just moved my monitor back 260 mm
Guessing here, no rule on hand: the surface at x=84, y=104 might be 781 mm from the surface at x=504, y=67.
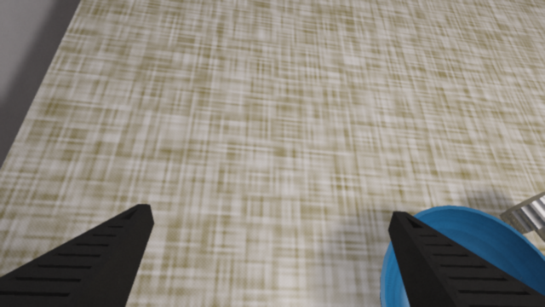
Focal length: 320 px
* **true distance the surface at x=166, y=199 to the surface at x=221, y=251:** 60 mm
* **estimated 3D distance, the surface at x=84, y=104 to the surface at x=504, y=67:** 475 mm
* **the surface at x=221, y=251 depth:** 239 mm
